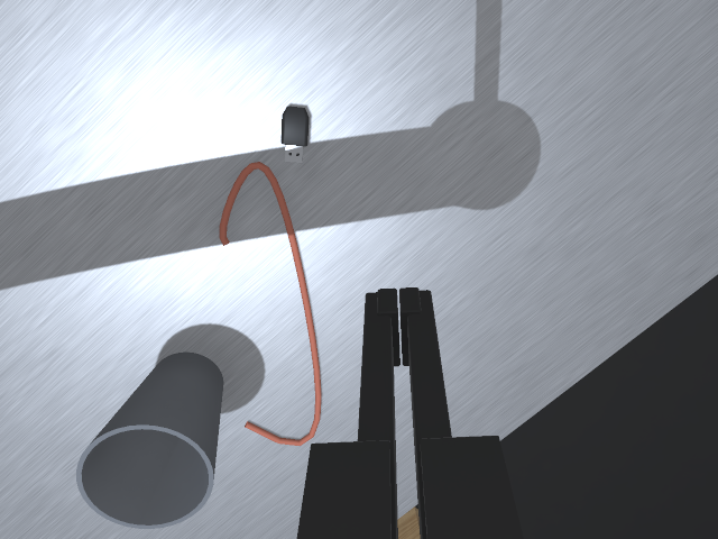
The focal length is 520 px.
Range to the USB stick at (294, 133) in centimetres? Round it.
36 cm
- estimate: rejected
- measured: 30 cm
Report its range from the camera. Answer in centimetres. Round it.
30 cm
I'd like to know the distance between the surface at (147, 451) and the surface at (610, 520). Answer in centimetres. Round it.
146 cm
